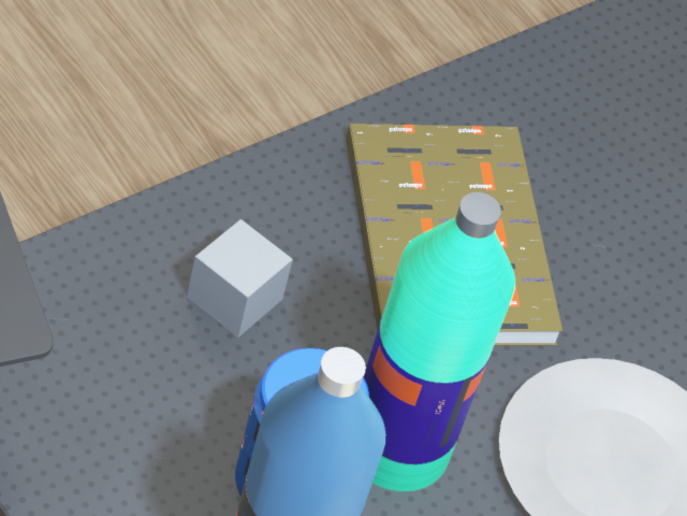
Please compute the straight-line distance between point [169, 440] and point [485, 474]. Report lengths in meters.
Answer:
0.26
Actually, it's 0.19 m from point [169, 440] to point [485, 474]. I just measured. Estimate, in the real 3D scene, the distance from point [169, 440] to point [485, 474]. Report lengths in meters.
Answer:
0.19
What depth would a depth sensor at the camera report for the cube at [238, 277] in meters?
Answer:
1.41
